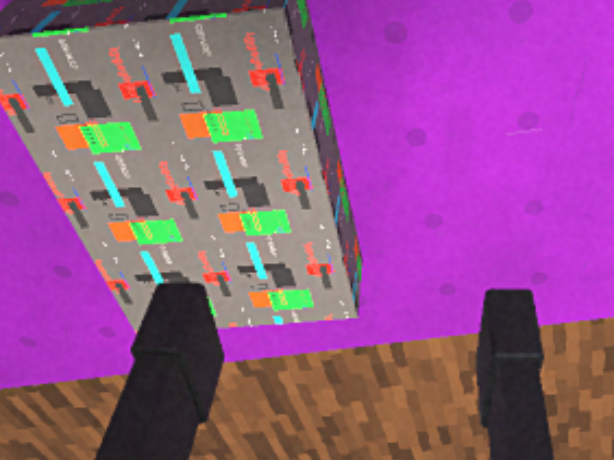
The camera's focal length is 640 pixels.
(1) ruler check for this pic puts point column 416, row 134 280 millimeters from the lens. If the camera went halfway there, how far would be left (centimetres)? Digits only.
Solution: 14
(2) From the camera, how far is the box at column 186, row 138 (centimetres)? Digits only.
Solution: 24.8
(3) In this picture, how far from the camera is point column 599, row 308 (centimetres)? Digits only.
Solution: 33.7
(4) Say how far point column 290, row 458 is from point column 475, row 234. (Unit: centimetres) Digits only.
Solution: 134.6
